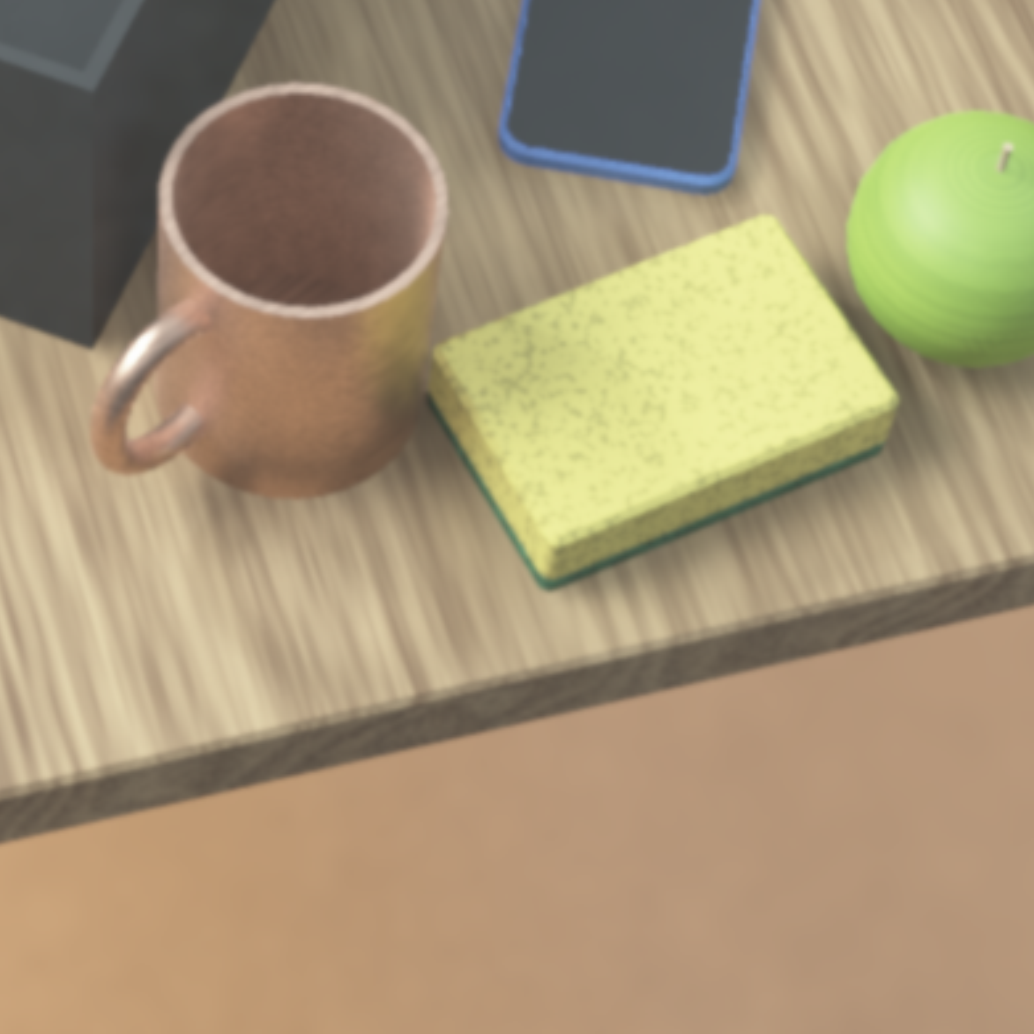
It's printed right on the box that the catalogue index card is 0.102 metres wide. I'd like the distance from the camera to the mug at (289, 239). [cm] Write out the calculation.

Physical span ≈ 7.3 cm
Edges: (161, 271), (433, 312)
Span in the image = √((433 - 161)² + (312 - 271)²) = 275 px
Focal length ≈ 3820 px
Depth = focal length · physical span / span in the image = 3820 · 7.3 / 275 = 101.4 cm
